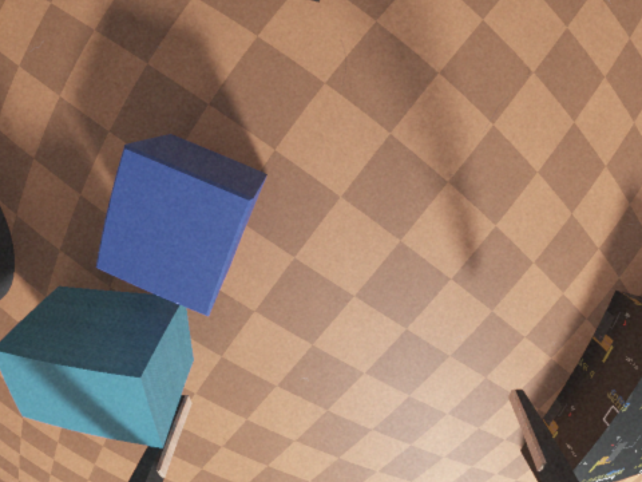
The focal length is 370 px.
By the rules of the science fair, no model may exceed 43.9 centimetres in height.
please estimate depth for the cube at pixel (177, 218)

approximately 7.8 centimetres

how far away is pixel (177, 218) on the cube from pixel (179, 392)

approximately 6.4 centimetres

